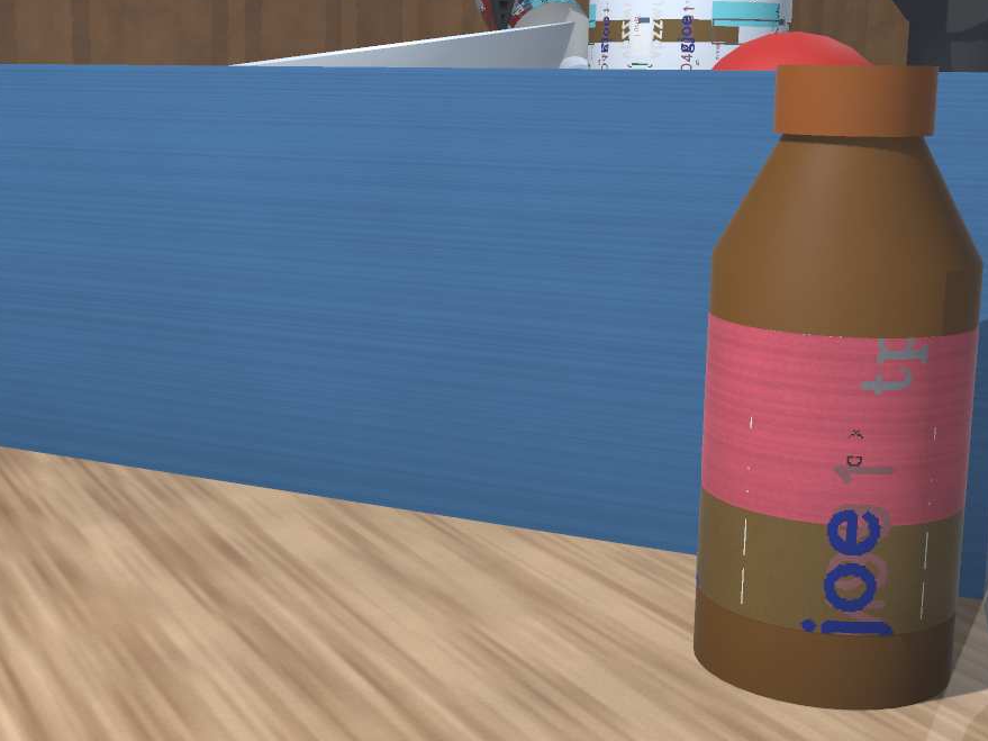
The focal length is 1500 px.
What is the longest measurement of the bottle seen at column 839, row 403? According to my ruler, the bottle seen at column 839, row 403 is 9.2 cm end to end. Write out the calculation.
Physical size = 9.2 cm (from the question)
Answer: 9.2 cm
